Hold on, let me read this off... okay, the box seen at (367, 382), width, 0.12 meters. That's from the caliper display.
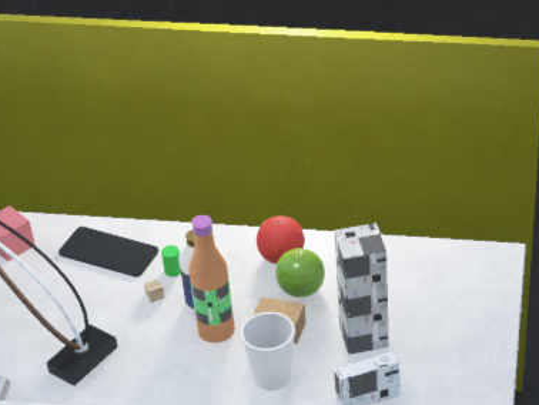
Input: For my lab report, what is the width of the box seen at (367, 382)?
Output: 0.12 meters
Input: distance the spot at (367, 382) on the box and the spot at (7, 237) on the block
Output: 0.85 meters
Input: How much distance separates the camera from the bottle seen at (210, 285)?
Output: 2.84 meters
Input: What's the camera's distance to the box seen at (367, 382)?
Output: 2.78 meters
